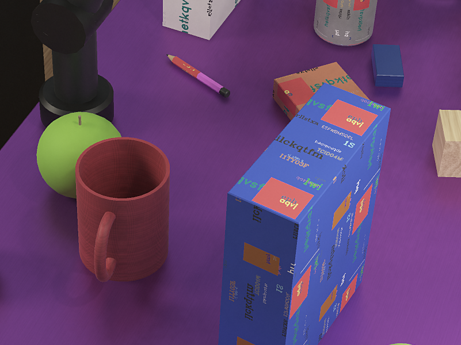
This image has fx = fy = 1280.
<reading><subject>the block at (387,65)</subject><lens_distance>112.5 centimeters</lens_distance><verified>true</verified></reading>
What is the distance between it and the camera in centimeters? In camera coordinates, the block at (387,65) has a depth of 112.5 centimeters.
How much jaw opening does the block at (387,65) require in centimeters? The width across the block at (387,65) works out to 2.6 centimeters.
